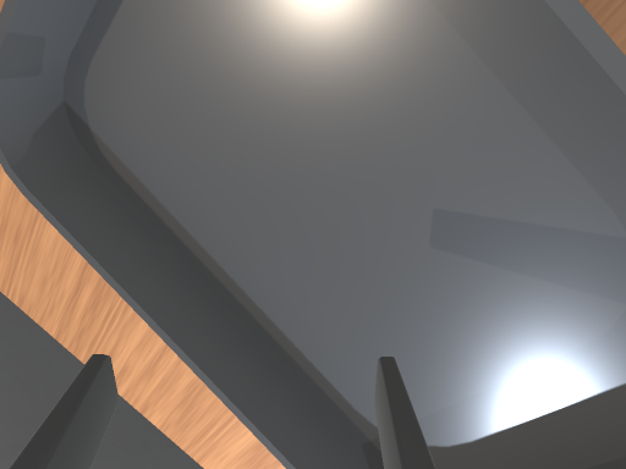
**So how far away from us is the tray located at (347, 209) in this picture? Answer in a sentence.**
It's about 222 mm away.

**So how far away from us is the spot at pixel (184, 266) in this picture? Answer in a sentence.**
It's 270 mm away.

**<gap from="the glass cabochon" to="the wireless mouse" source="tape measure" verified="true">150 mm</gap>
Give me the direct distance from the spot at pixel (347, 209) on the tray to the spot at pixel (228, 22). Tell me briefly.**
91 mm or so.

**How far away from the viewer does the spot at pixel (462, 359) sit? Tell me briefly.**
Estimated at 232 mm.

